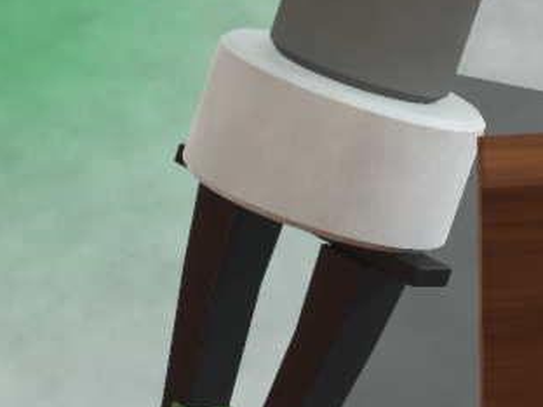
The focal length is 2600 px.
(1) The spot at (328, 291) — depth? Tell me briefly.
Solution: The distance between the lens and the spot at (328, 291) is 719 mm.
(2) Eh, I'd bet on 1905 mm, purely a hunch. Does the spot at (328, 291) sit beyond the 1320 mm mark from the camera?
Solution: No
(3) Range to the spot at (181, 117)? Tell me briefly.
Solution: Measured from the camera, the spot at (181, 117) is 2462 mm away.
